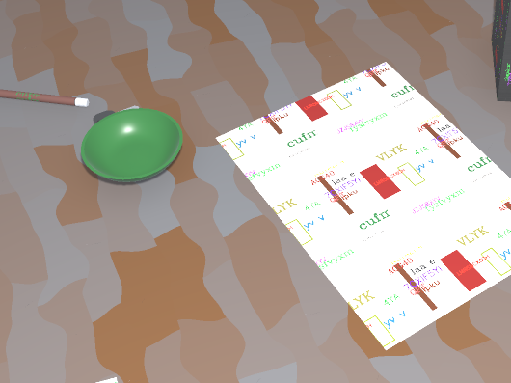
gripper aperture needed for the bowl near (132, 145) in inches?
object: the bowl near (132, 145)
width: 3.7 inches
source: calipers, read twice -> 3.7 inches
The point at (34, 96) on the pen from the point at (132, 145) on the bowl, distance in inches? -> 5.1 inches
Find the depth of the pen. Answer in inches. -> 39.1 inches
